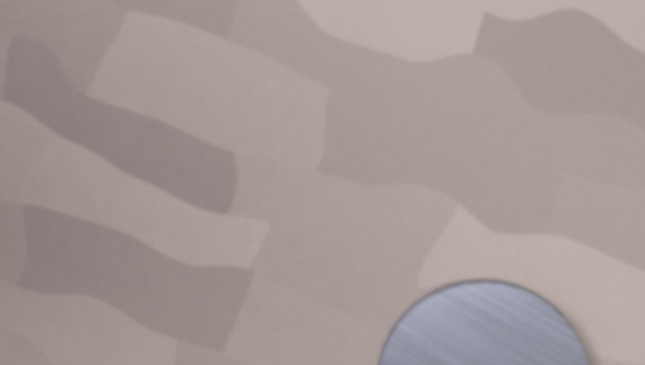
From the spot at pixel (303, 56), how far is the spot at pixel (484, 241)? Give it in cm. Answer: 3.1
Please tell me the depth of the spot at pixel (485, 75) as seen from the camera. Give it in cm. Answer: 12.7
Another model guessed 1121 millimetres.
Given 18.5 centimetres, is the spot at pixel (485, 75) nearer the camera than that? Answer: yes
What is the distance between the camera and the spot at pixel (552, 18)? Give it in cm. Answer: 12.6
